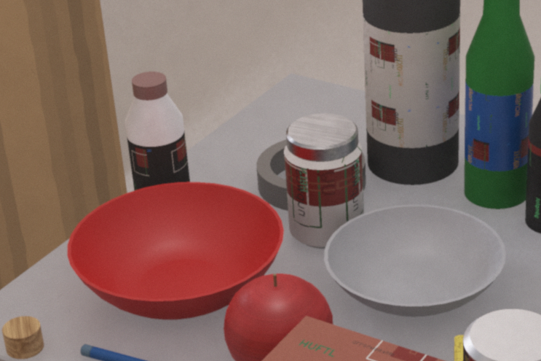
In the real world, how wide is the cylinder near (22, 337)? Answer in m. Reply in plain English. roughly 0.029 metres
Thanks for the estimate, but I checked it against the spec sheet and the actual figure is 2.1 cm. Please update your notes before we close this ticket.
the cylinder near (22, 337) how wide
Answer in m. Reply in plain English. It's 0.021 metres, as stated.
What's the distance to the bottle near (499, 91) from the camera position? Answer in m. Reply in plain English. It's 0.863 metres away.
